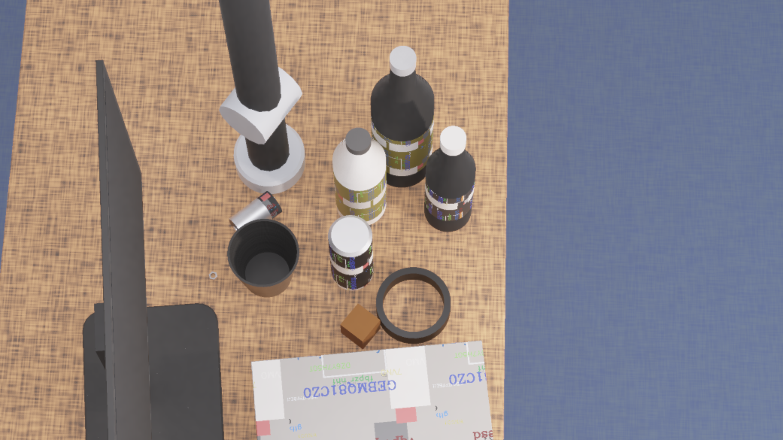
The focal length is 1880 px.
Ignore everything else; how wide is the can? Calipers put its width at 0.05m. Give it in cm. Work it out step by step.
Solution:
Real span ≈ 5.0 cm (as stated)
There's nothing to calculate: the width is 5.0 cm.
